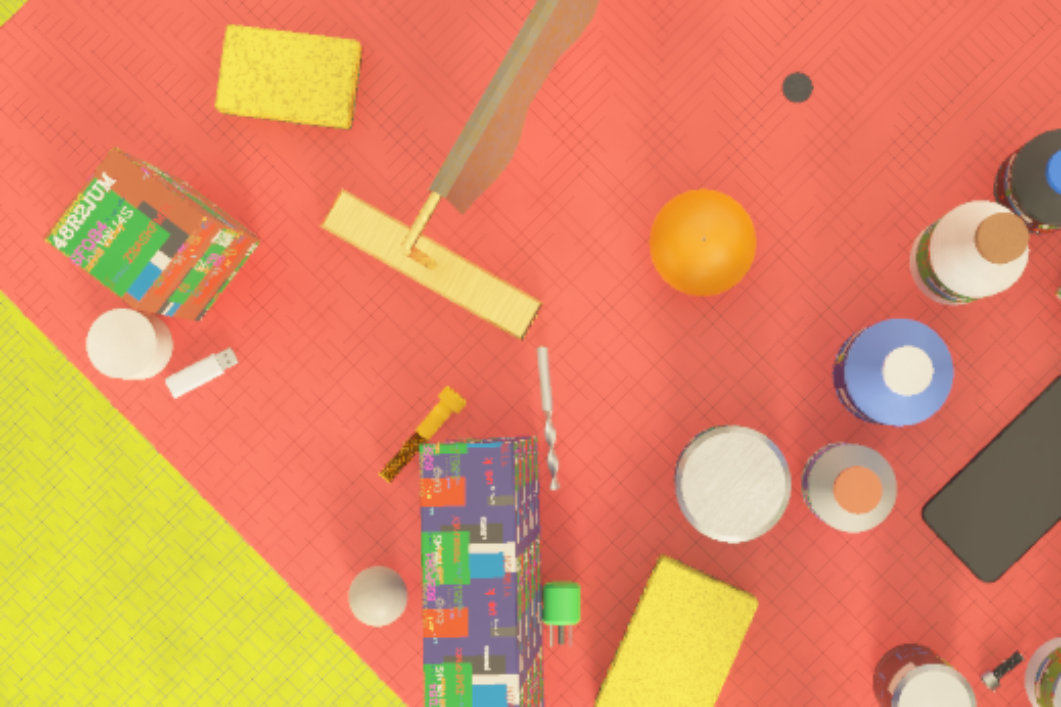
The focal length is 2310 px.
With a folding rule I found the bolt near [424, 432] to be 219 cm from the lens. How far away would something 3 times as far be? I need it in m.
6.57 m
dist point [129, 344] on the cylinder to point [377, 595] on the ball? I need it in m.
0.33 m
